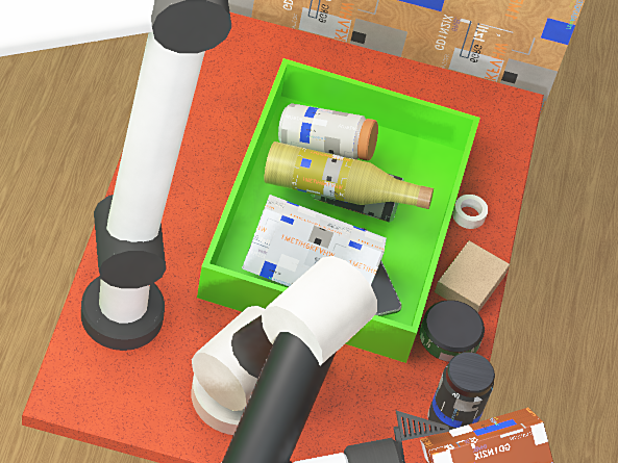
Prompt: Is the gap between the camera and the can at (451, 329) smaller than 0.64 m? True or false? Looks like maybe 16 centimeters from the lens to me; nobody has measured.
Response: false

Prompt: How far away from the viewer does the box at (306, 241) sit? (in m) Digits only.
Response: 2.4

